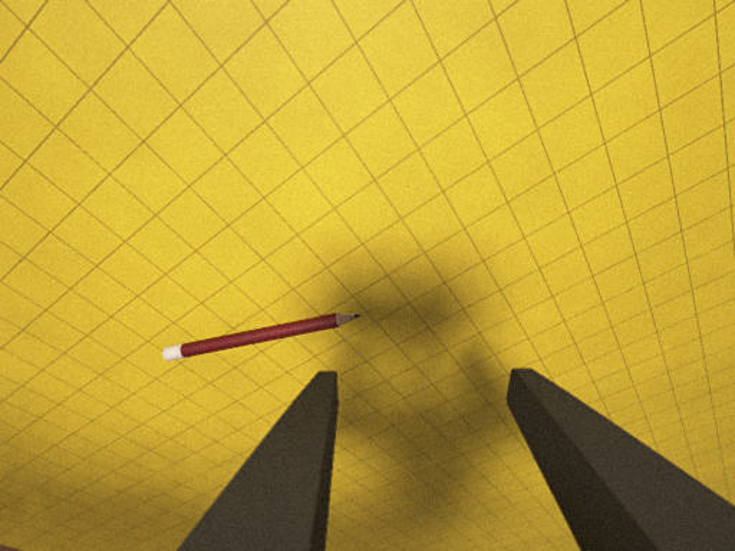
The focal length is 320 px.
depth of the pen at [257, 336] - 6 inches.
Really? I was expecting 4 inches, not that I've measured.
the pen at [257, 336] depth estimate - 6 inches.
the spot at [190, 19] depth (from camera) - 4 inches.
